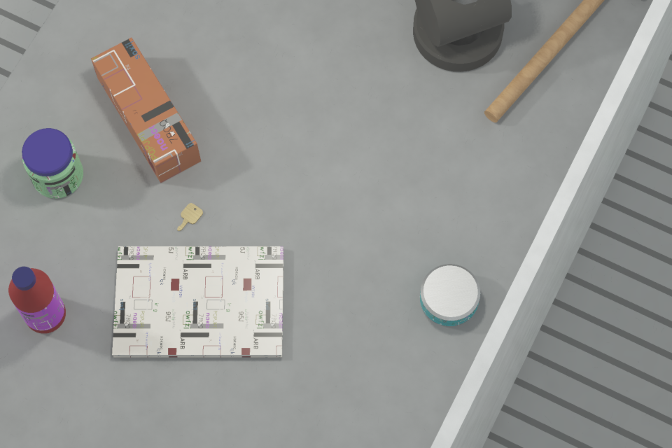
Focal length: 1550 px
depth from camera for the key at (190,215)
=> Maybe 228 centimetres.
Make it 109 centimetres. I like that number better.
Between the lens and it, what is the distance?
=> The camera is 228 centimetres from the key at (190,215).
